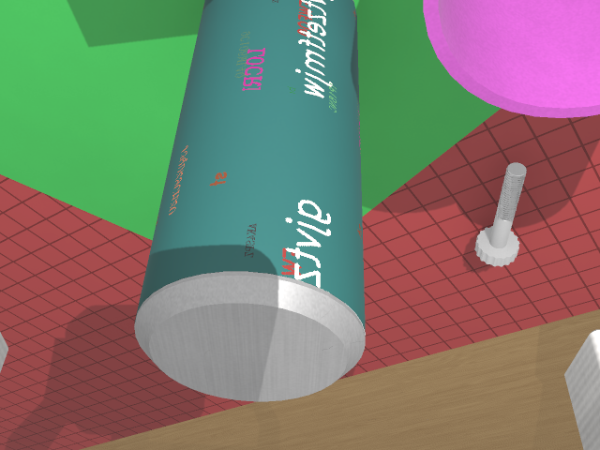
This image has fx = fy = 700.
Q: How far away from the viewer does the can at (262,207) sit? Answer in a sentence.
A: The camera is separated from the can at (262,207) by 0.152 meters.
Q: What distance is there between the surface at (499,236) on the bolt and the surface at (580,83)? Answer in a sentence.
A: The distance from the surface at (499,236) on the bolt to the surface at (580,83) is 0.156 meters.
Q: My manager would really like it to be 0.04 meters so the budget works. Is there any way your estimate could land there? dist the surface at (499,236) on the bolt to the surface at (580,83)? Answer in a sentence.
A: A straight line from the surface at (499,236) on the bolt to the surface at (580,83) would be 0.156 meters long.
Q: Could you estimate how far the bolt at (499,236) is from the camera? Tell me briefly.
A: The depth of the bolt at (499,236) is 0.313 meters.
